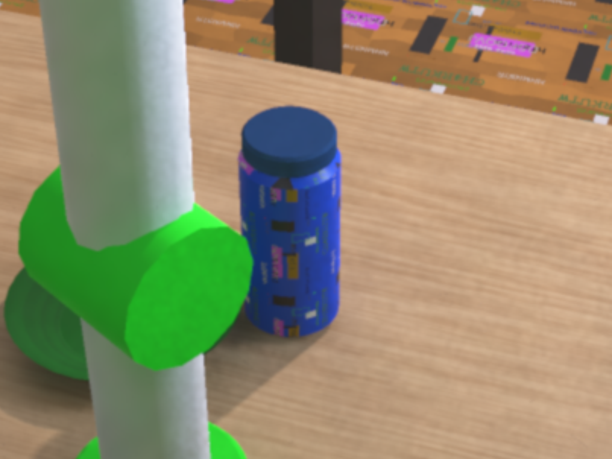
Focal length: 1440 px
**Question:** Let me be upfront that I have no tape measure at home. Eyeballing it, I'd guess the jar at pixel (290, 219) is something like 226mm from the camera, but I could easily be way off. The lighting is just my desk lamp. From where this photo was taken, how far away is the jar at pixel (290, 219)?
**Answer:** 860mm

